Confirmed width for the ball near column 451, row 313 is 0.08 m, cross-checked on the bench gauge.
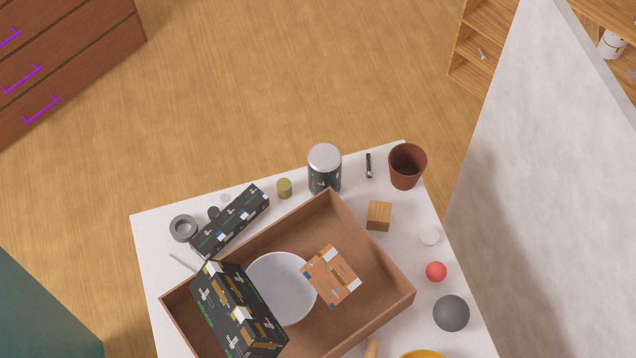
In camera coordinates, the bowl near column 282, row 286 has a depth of 1.59 m.
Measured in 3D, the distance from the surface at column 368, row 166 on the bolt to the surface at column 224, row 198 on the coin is 0.36 m.
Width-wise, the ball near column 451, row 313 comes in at 0.08 m.
